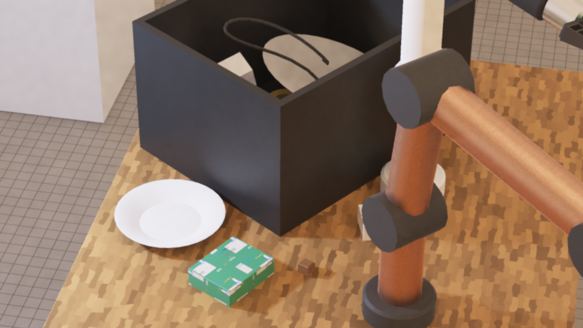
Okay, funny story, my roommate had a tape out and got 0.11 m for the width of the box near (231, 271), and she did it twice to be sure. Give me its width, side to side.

0.11 m

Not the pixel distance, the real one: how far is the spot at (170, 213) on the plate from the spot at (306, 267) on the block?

Approximately 0.26 m

